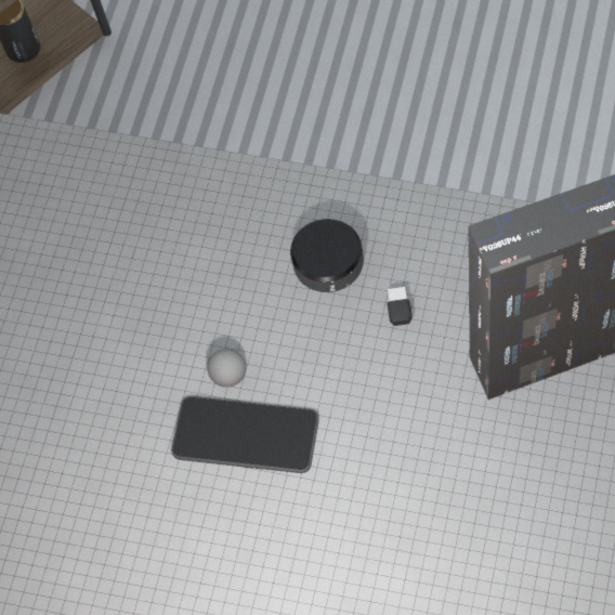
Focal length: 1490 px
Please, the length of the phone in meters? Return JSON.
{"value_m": 0.16}
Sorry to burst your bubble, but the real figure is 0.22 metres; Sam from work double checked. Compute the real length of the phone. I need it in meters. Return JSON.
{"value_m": 0.22}
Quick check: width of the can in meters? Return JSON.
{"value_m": 0.12}
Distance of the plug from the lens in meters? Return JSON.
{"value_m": 2.43}
